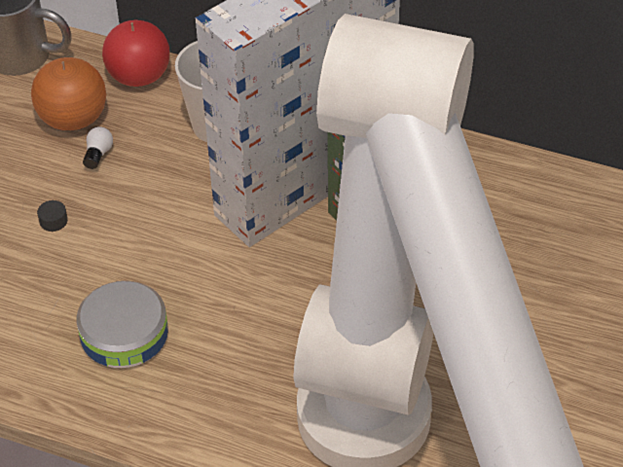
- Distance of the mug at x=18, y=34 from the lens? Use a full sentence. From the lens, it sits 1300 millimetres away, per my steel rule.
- The depth of the mug at x=18, y=34 is 1300 millimetres.
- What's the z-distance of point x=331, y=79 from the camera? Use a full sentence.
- Measured from the camera, point x=331, y=79 is 906 millimetres away.
